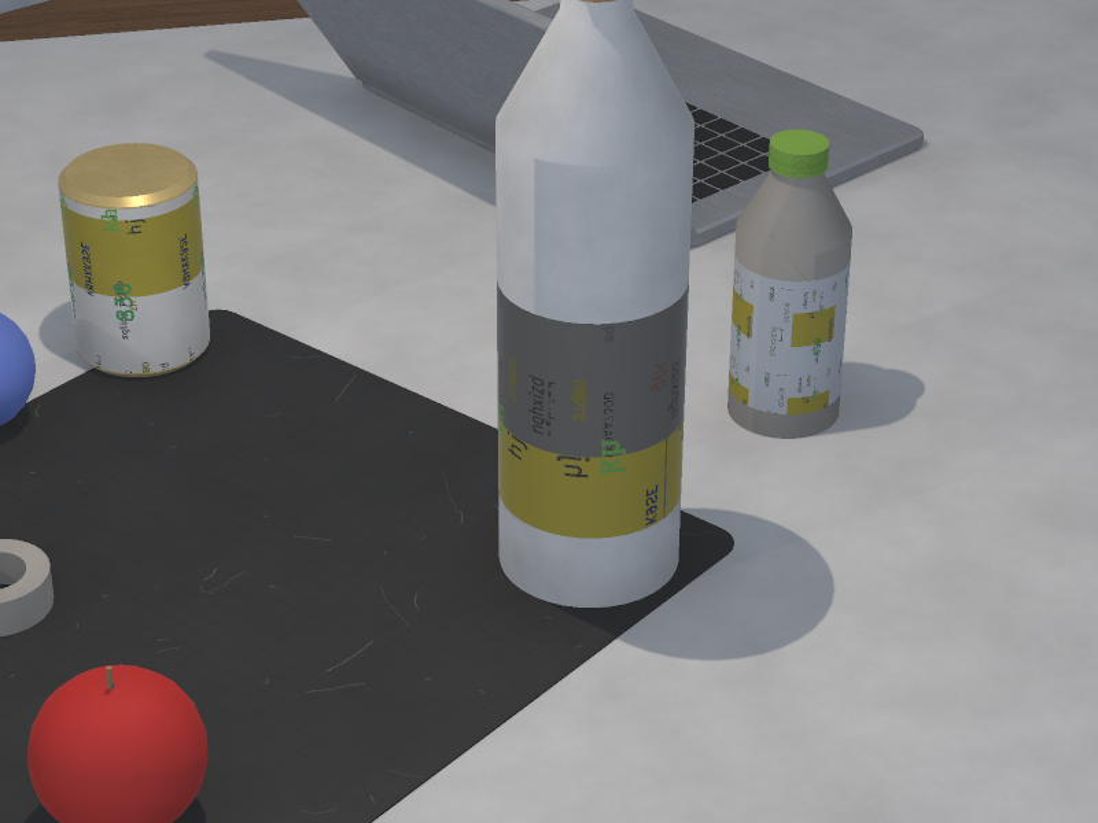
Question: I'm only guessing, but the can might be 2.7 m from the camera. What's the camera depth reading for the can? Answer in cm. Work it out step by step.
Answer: Physical size ~ 12.7 cm
Opposite edges: (124, 144), (149, 376)
Size in the image = sqrt((149 - 124)**2 + (376 - 144)**2) = 233 px
Focal length ~ 2500 px
Depth = focal length * physical size / size in the image = 2500 * 12.7 / 233 = 136.3 cm
